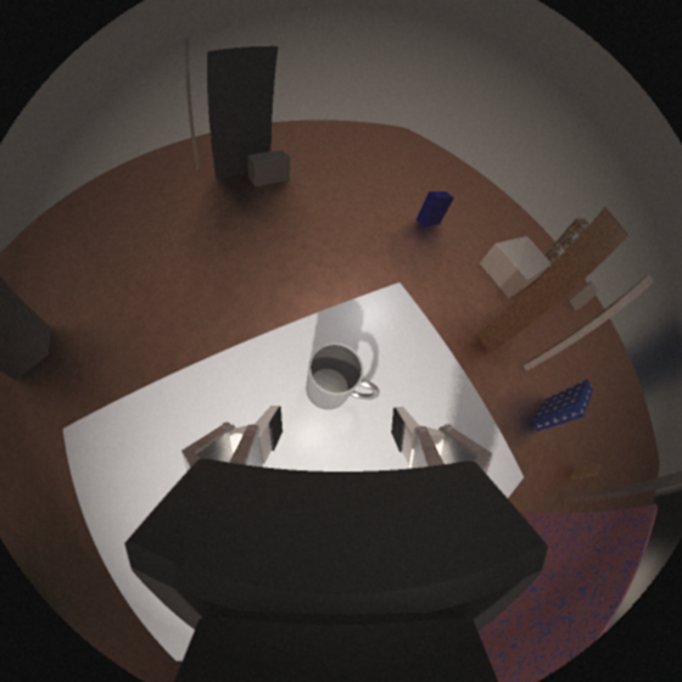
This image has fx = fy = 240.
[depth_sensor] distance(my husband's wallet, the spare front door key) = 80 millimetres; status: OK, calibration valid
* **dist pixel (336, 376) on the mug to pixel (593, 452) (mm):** 2421
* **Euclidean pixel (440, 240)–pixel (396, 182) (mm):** 975
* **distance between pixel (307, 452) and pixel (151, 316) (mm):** 1261
